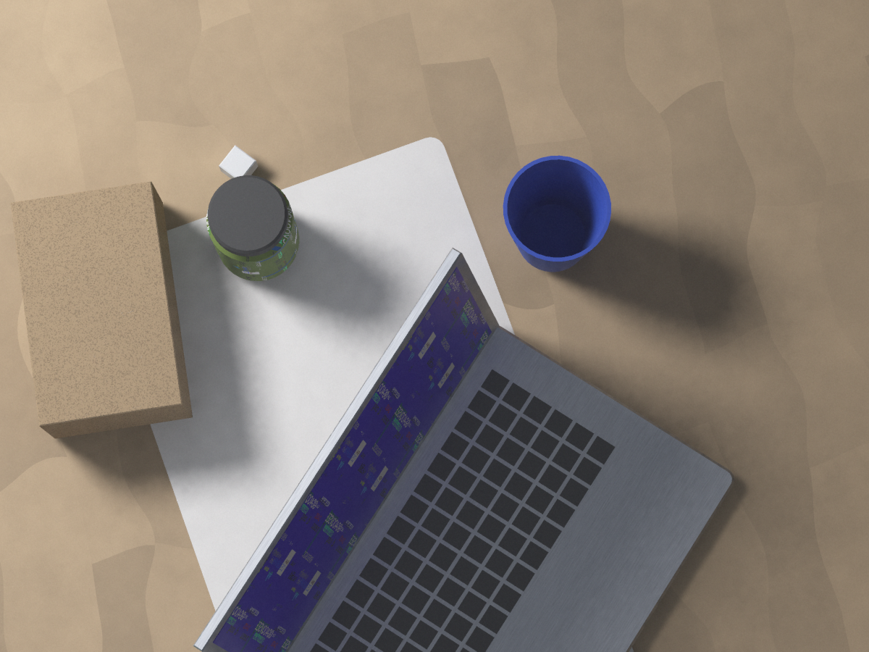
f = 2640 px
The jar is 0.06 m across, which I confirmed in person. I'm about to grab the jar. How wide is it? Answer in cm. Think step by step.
Real span ≈ 6.0 cm (your figure)
So the width is 6.0 cm.
